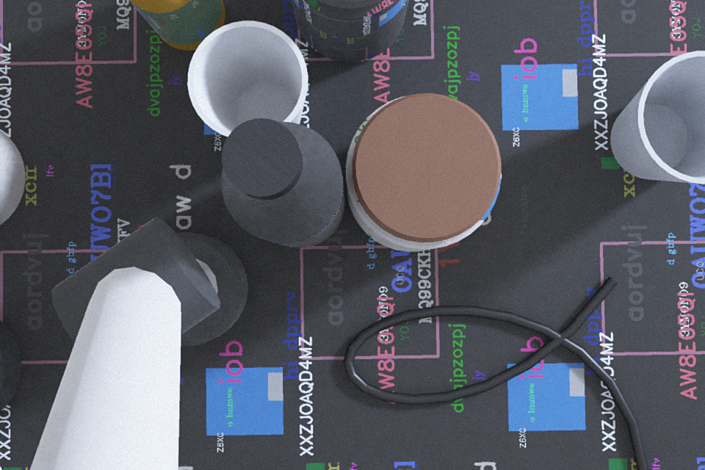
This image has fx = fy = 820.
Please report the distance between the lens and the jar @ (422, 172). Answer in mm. 426 mm
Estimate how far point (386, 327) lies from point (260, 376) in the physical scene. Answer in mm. 89 mm
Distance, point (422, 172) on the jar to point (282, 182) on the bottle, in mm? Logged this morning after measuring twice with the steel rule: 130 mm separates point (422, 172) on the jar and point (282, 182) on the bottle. 130 mm
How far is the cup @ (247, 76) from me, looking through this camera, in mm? 522 mm
